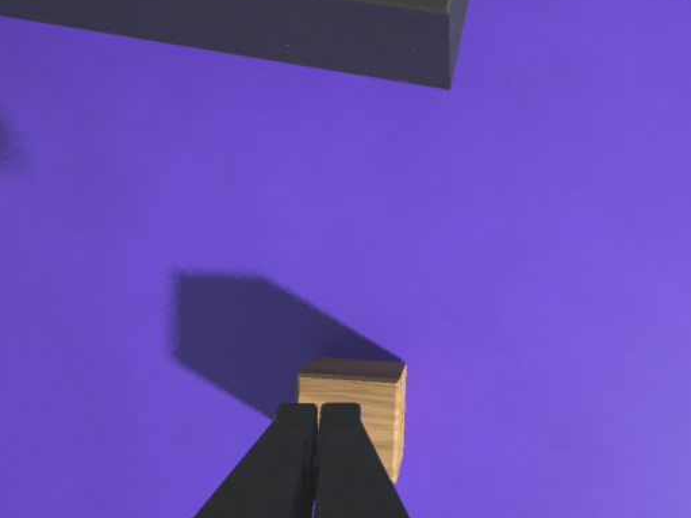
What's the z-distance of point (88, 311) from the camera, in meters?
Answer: 0.256
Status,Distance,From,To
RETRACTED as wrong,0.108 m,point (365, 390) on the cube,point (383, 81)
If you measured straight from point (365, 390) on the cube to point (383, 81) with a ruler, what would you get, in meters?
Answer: 0.105
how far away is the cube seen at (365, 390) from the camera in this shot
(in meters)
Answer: 0.208
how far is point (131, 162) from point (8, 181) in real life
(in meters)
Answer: 0.05
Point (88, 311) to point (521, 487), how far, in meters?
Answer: 0.167
